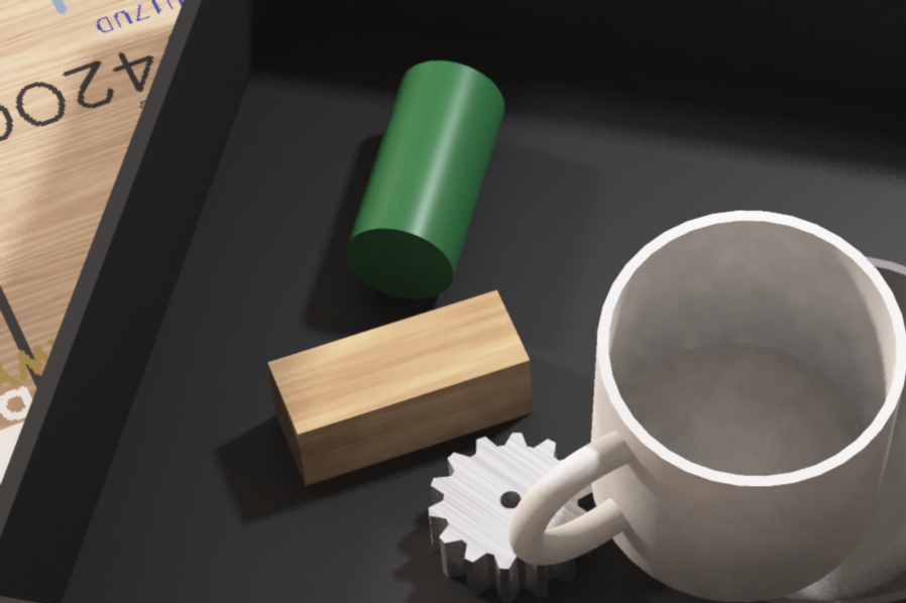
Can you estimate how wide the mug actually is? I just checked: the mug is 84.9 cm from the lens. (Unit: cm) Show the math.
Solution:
Distance from the camera ≈ 84.9 cm (given)
Endpoints: (595, 375), (889, 440)
Apparent span = √((889 - 595)² + (440 - 375)²) = 301 px
Focal length ≈ 3790 px
Physical span = distance from the camera × apparent span / focal length = 84.9 × 301 / 3790 = 6.7 cm
